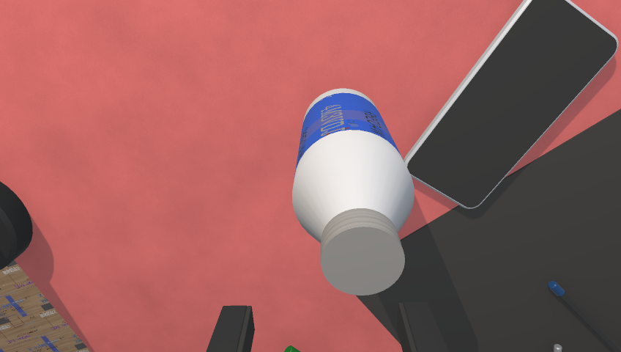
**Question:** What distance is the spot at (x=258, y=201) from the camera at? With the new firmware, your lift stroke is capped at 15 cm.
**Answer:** Along the camera's viewing axis, the spot at (x=258, y=201) is 31.3 cm out.

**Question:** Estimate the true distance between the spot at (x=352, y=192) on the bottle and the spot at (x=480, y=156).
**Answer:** The spot at (x=352, y=192) on the bottle and the spot at (x=480, y=156) are 16.8 cm apart.

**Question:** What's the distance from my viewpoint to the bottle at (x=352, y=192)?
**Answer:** The bottle at (x=352, y=192) sits 15.4 cm from the camera.

